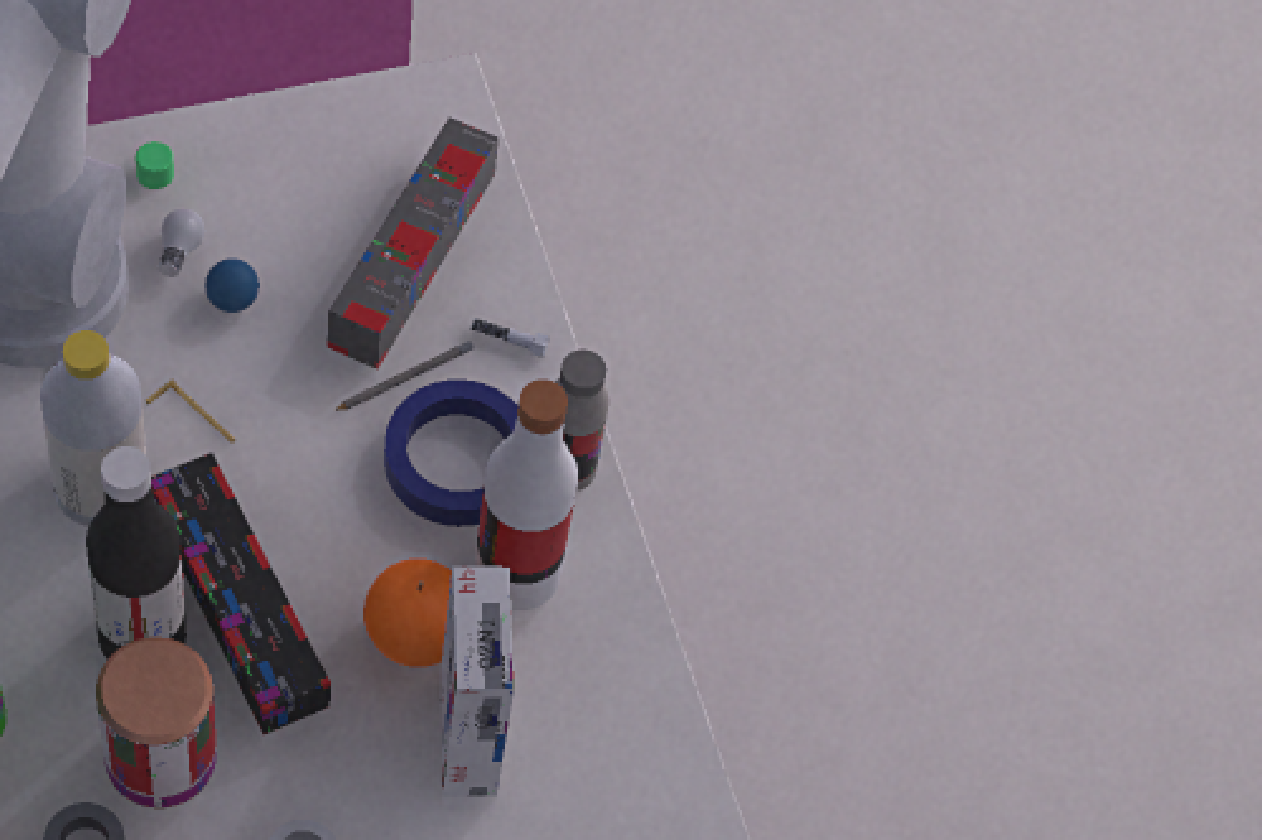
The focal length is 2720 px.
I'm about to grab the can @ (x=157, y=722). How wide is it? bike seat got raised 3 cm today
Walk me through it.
Depth ≈ 170.8 cm
Edges: (100, 725), (214, 719)
Span in the image = sqrt((214 - 100)^2 + (725 - 719)^2) = 114 px
True span = depth * span in the image / focal length = 170.8 * 114 / 2720 = 7.2 cm
